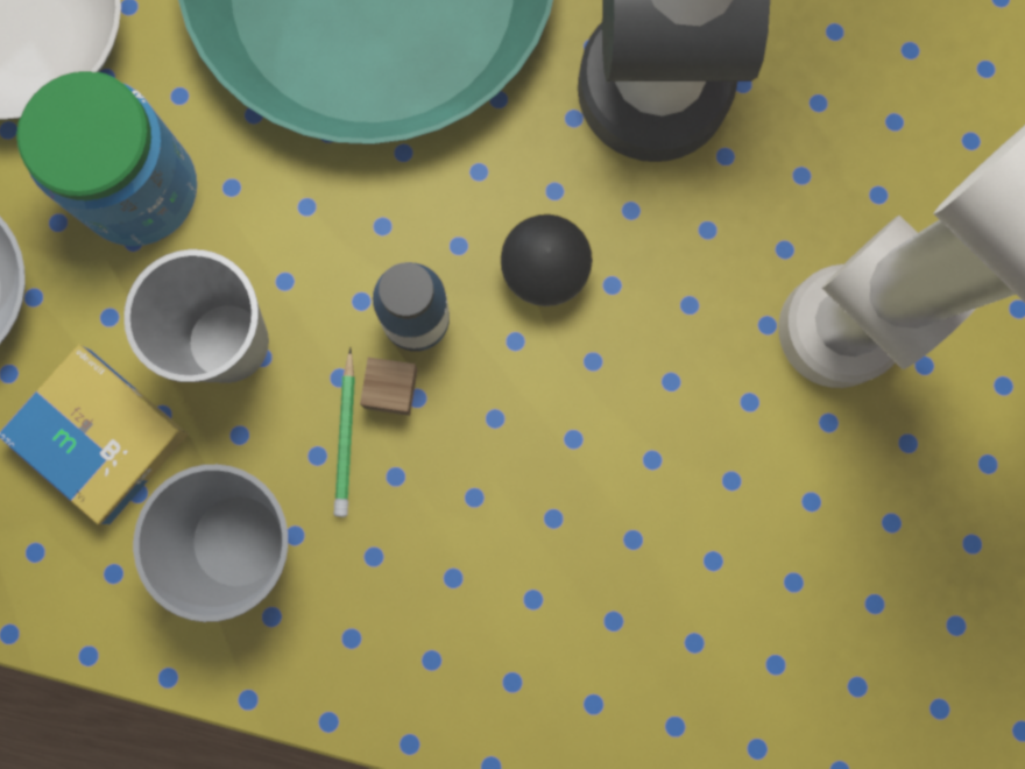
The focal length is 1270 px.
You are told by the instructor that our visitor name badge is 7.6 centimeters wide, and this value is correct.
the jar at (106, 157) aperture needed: 7.4 centimeters
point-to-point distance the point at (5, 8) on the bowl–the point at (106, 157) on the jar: 20.7 centimeters
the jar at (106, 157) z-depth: 69.7 centimeters
